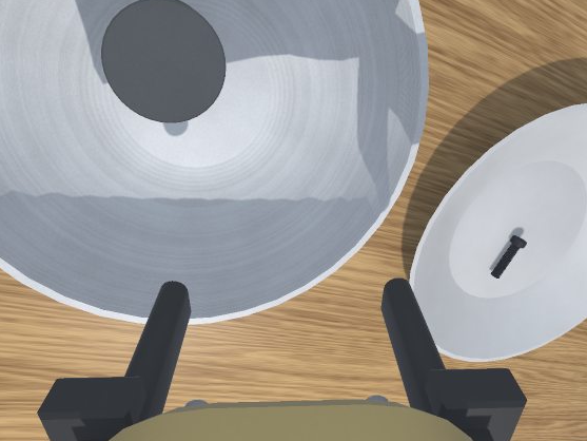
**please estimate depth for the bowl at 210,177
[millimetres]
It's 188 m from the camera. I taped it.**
It looks closer to 188 mm, so I'd double-check that 188 m.

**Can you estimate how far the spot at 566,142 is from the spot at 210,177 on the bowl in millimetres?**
About 195 mm

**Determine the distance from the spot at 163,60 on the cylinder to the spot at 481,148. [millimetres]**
About 183 mm

